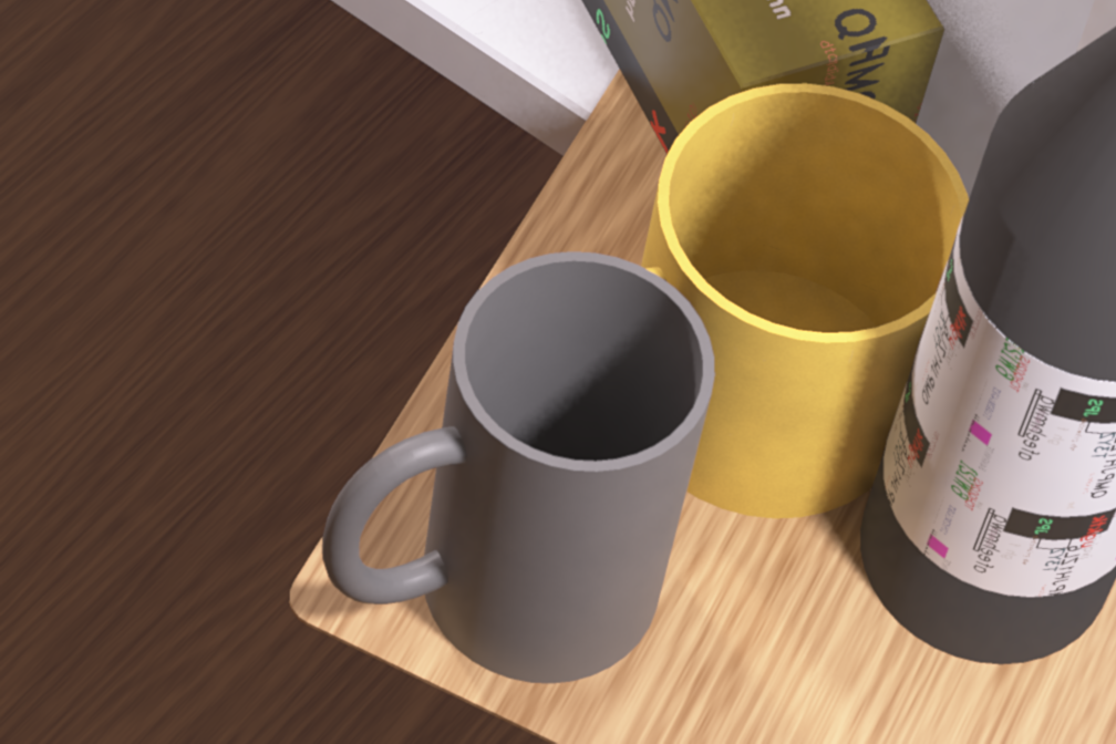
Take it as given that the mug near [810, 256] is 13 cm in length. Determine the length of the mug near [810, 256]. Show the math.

True size ≈ 13.0 cm, as given
So the length is 13.0 cm.
